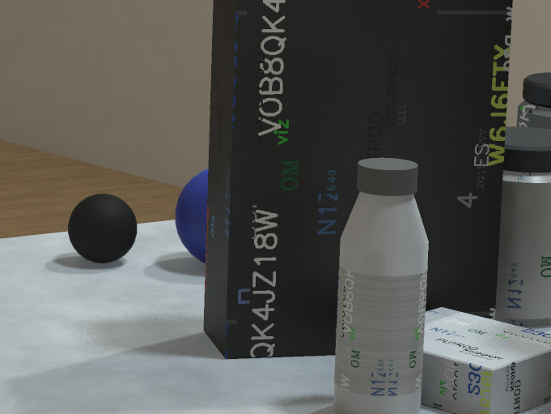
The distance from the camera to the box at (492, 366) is 47.9 inches.
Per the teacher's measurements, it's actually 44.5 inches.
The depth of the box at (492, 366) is 44.5 inches.
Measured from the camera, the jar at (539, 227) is 50.5 inches away.
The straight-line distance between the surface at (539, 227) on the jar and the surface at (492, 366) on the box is 6.7 inches.
